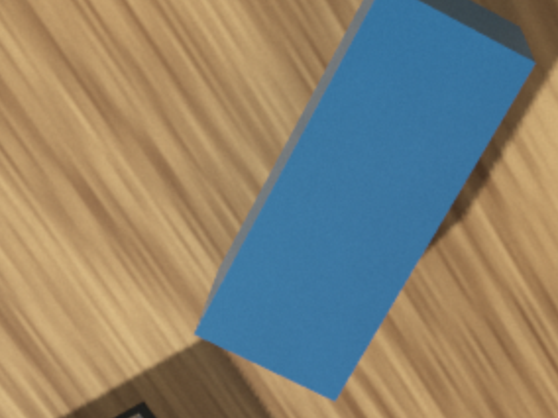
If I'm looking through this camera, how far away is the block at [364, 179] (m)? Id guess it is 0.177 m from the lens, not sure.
Approx. 0.203 m.
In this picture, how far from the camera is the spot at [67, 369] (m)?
Approx. 0.255 m.
